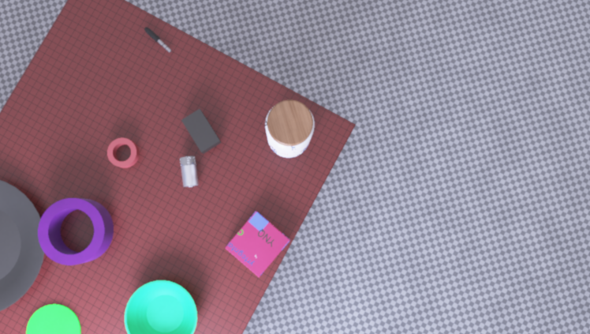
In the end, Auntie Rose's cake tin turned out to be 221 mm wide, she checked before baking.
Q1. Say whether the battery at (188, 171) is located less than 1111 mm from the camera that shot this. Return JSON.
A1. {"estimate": true}

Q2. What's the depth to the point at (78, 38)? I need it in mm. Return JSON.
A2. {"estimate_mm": 930}

